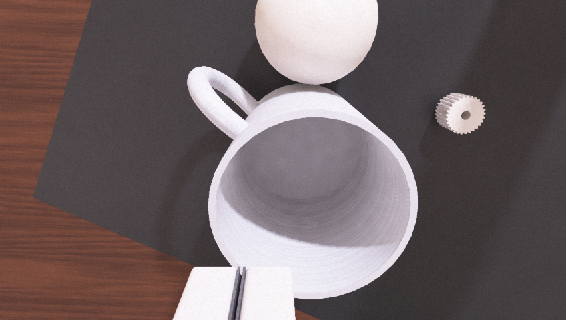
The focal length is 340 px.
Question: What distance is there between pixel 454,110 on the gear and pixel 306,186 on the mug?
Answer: 4.4 inches

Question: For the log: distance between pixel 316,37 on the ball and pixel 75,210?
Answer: 8.9 inches

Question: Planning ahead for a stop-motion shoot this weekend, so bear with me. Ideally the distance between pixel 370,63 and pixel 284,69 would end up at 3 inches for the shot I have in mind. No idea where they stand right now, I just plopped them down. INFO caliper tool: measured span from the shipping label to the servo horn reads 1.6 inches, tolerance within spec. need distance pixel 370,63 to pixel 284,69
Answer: 2.9 inches

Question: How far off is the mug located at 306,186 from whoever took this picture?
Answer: 9.7 inches

